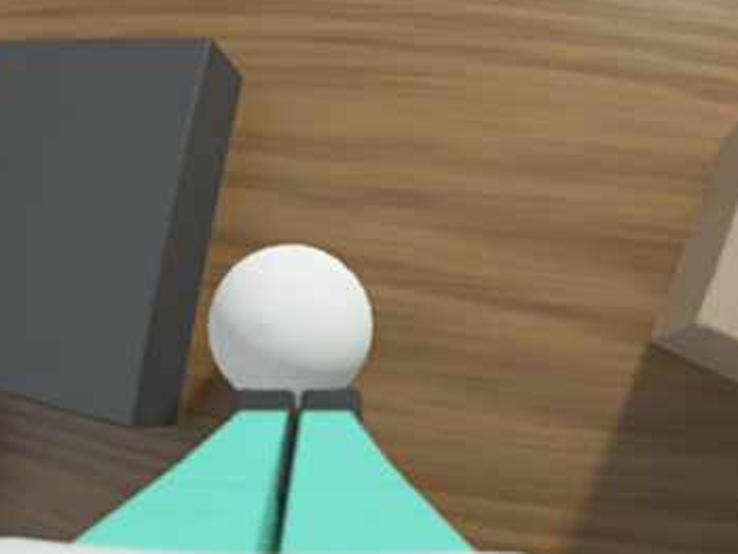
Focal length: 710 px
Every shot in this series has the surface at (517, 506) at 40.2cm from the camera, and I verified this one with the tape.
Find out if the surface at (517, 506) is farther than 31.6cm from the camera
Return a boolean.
true
